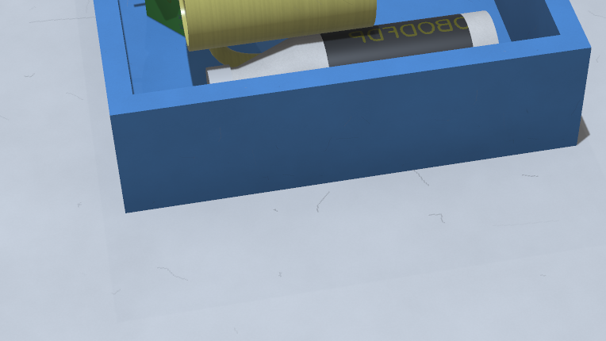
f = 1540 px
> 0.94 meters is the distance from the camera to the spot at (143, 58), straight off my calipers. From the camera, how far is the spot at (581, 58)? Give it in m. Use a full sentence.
The distance between the lens and the spot at (581, 58) is 0.834 meters.
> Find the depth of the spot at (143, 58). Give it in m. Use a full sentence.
The distance from the camera to the spot at (143, 58) is 0.94 meters.
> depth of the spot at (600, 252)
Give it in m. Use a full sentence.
The camera is separated from the spot at (600, 252) by 0.827 meters.
